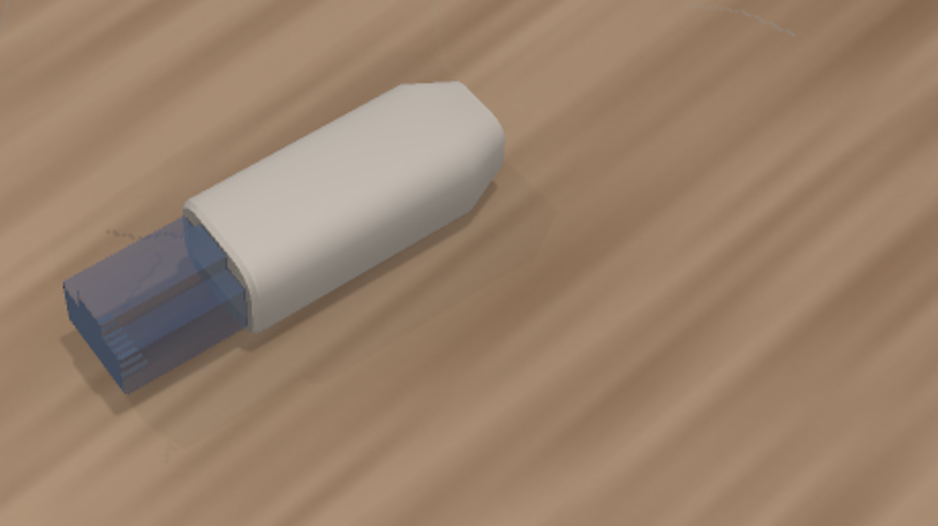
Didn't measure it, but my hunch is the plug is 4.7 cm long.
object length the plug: 5 cm.
